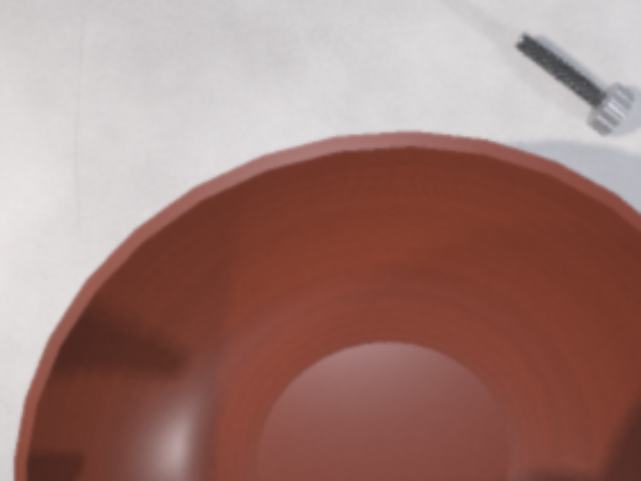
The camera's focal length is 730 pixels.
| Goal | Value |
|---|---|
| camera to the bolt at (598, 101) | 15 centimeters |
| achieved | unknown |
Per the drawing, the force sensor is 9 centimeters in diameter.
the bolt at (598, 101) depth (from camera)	18 centimeters
